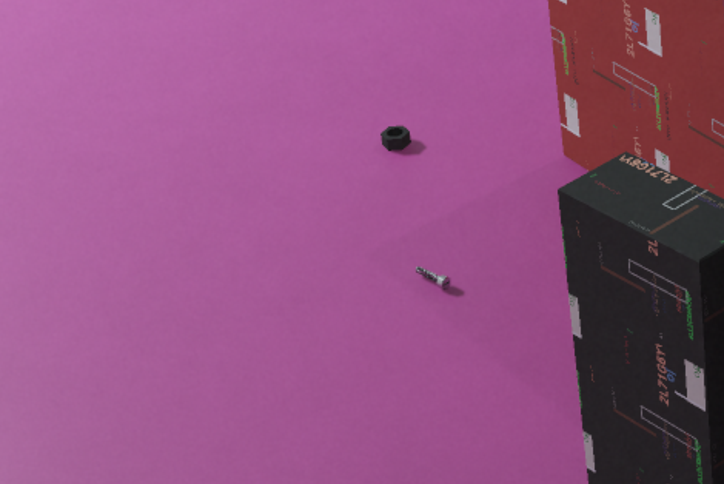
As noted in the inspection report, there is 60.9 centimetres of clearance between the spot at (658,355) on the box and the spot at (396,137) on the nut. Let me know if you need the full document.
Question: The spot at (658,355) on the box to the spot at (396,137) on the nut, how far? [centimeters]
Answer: I get 60.9 centimetres.

